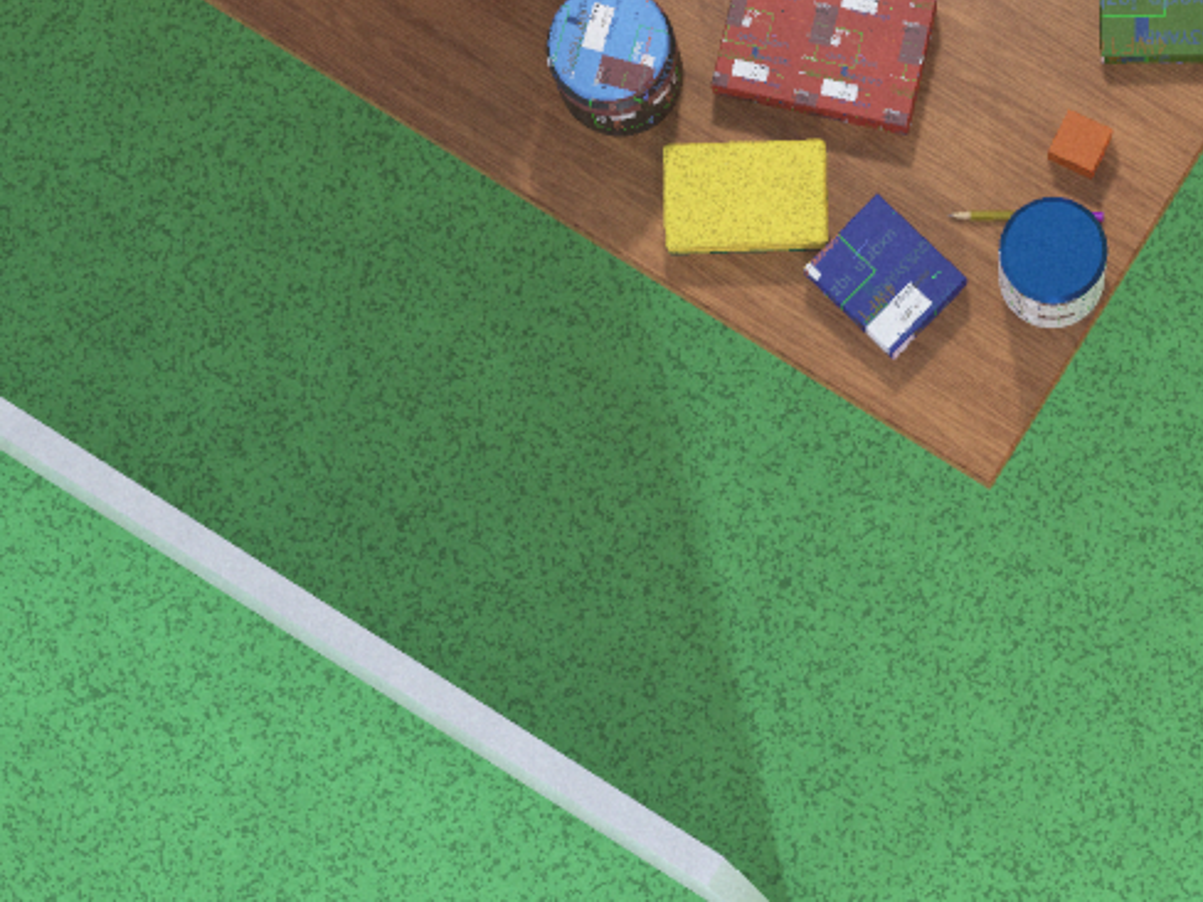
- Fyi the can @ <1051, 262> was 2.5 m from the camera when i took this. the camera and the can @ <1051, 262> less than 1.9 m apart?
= no
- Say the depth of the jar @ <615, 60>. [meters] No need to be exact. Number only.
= 2.5
